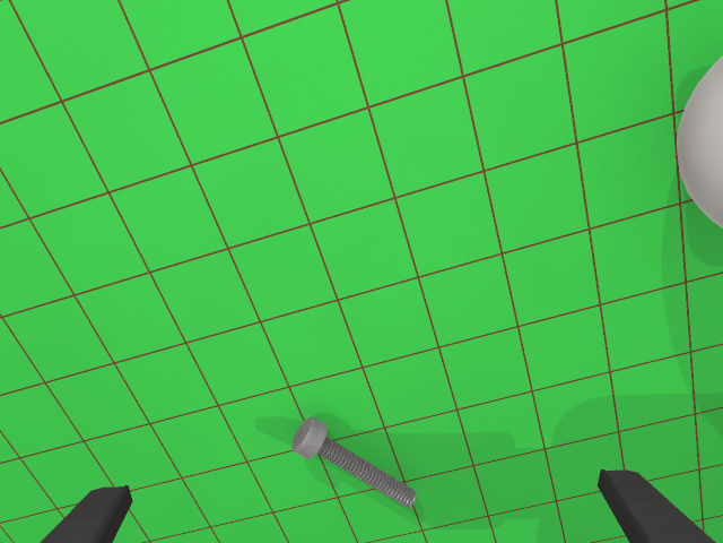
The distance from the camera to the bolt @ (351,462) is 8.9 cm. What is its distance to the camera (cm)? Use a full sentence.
The bolt @ (351,462) has a depth from the camera of 8.9 centimeters.
